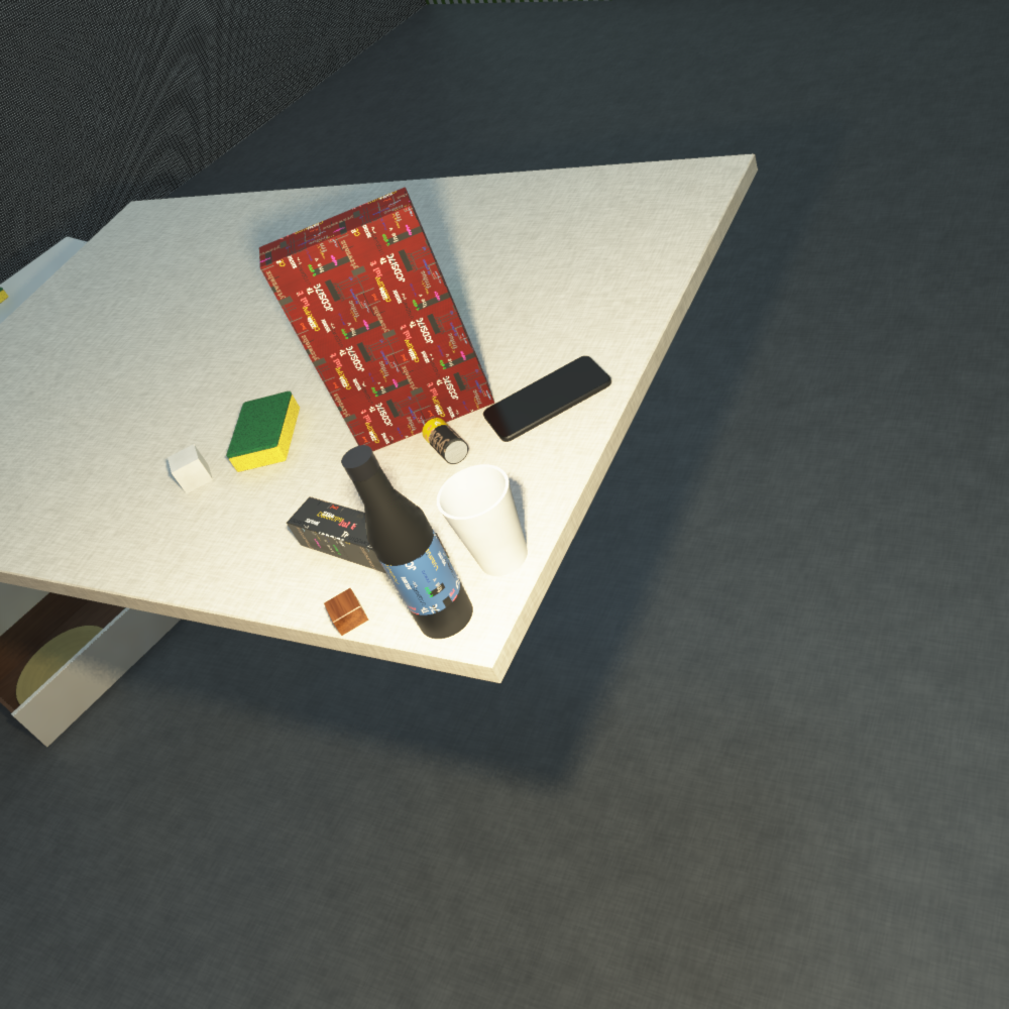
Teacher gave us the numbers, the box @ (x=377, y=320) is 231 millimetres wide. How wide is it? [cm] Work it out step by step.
True size = 23.1 cm, as given
There's nothing to calculate: the width is 23.1 cm.
